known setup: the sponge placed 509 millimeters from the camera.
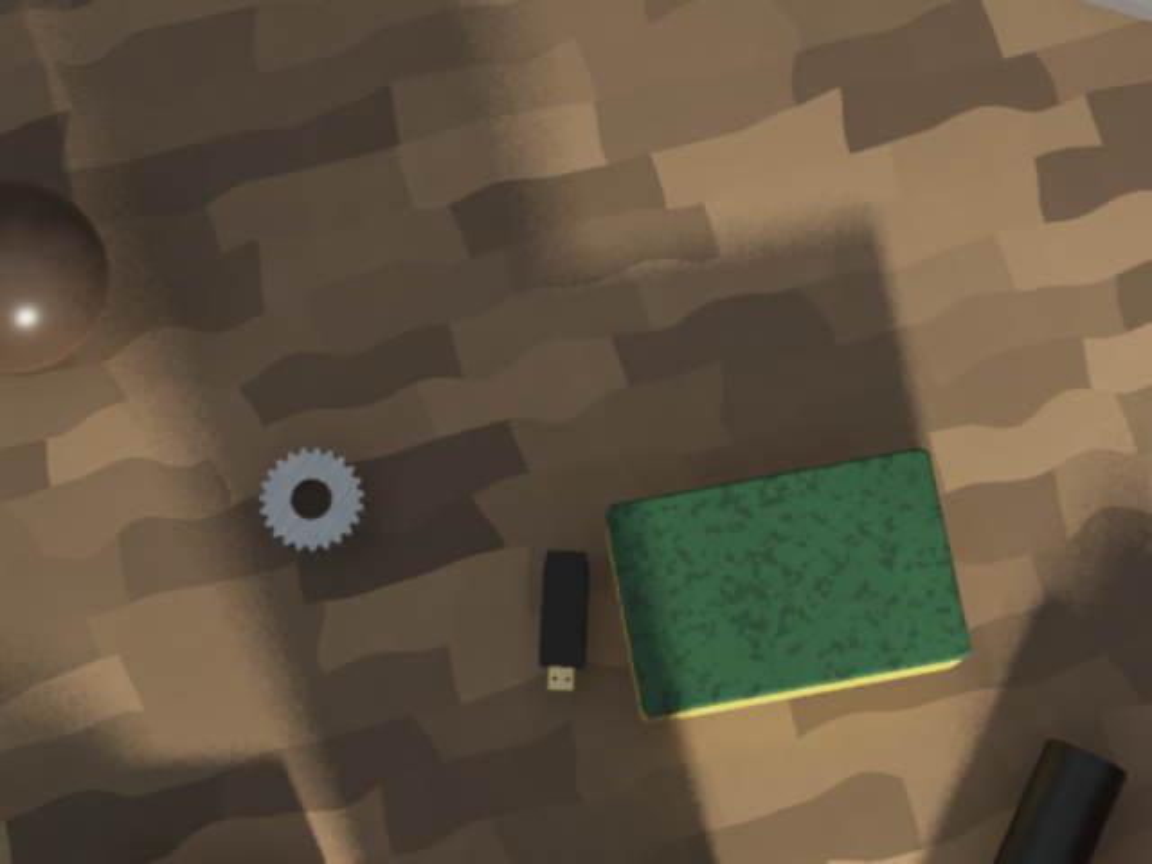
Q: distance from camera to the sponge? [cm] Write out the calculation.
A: Distance = 50.9 cm, as given
No estimate is needed, so the answer is 50.9 cm.
